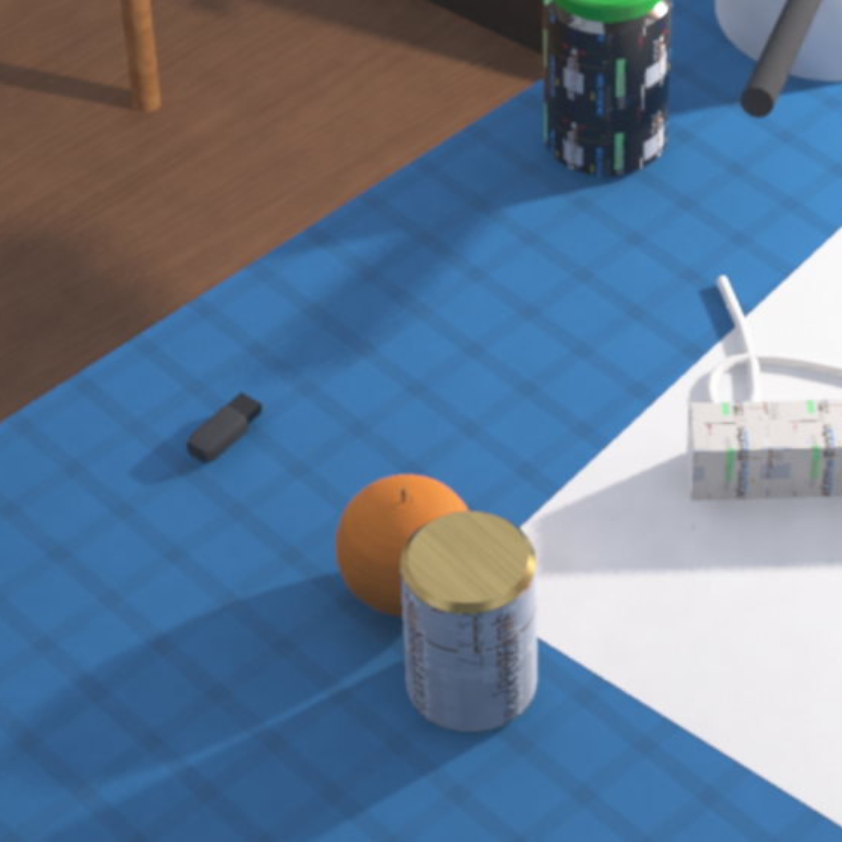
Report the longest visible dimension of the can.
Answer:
0.13 m
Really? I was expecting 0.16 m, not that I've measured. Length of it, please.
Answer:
0.13 m
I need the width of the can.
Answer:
0.07 m
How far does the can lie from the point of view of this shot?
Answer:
1.68 m
